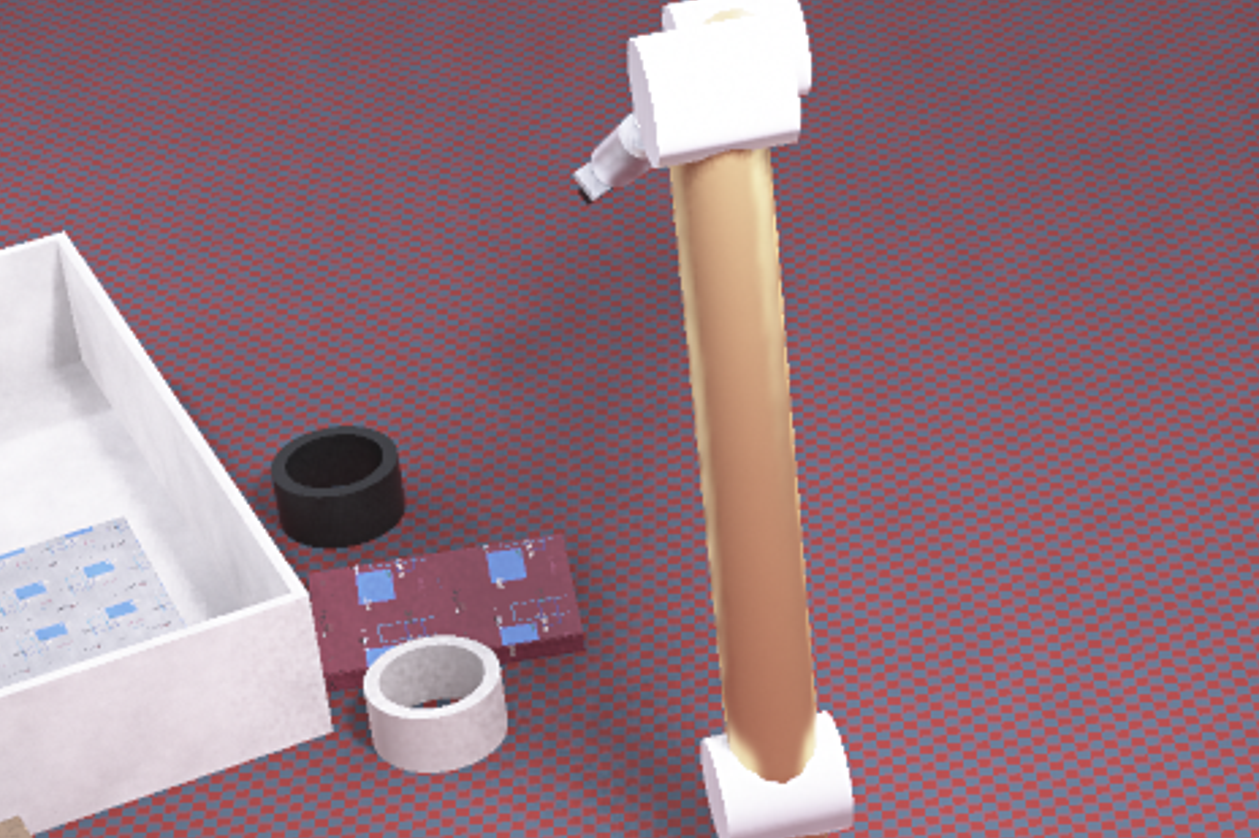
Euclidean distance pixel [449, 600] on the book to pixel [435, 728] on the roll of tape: 0.6 feet.
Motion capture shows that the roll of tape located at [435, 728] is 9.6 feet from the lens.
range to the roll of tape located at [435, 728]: 9.6 feet.
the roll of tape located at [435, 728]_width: 0.3 feet.
